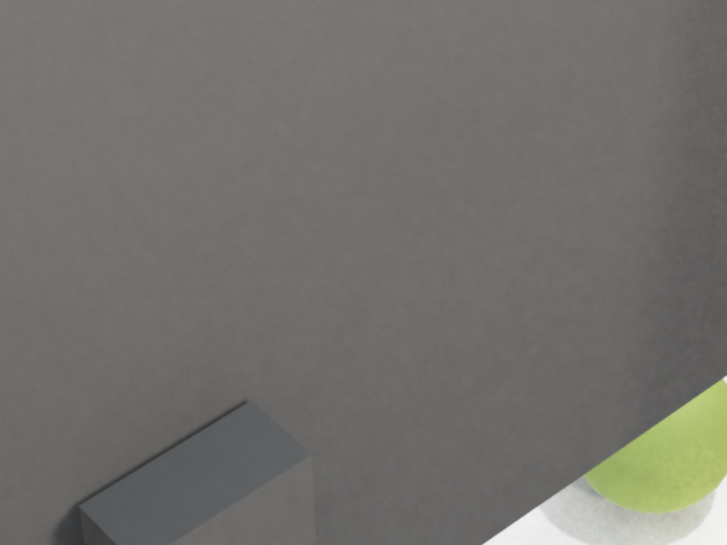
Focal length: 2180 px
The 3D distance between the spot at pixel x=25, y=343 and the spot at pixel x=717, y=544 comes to 0.46 m.
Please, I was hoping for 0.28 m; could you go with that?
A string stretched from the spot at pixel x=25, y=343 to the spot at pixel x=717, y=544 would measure 0.46 m.
